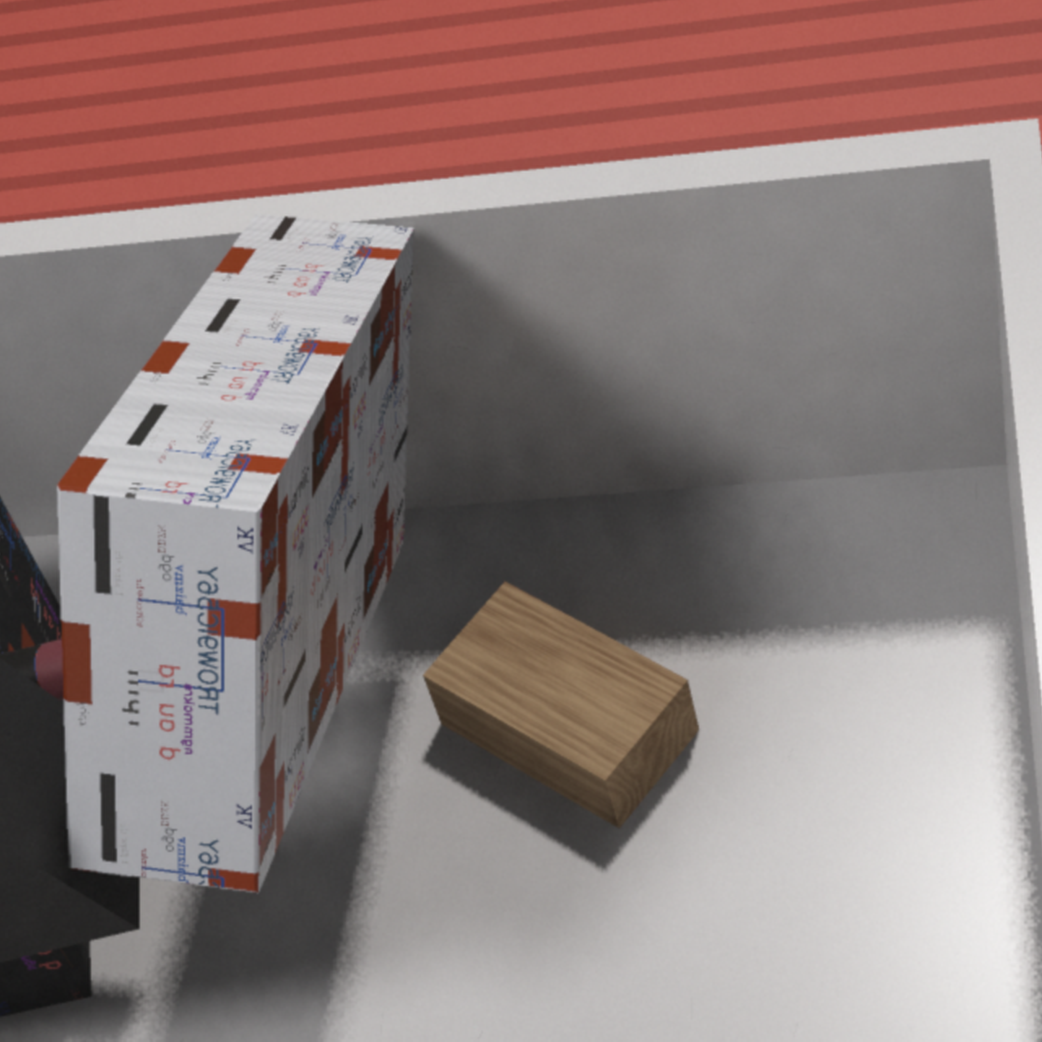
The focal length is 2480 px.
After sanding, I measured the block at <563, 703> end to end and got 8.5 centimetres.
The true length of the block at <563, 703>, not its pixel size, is 8.5 centimetres.
